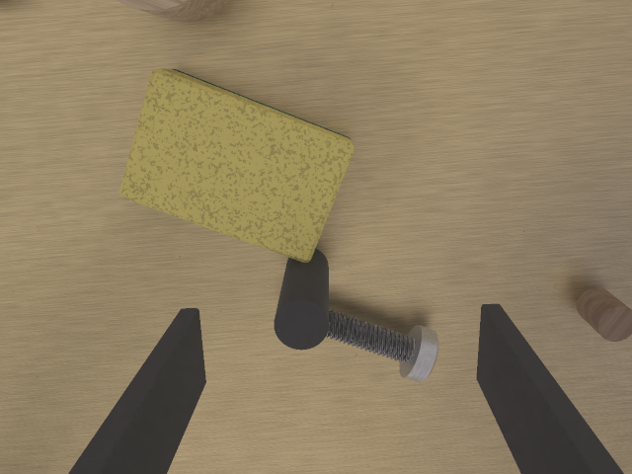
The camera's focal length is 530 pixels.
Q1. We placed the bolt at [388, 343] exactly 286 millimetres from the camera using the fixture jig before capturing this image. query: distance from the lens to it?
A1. 286 millimetres

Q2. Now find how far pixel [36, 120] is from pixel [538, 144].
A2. approximately 261 millimetres

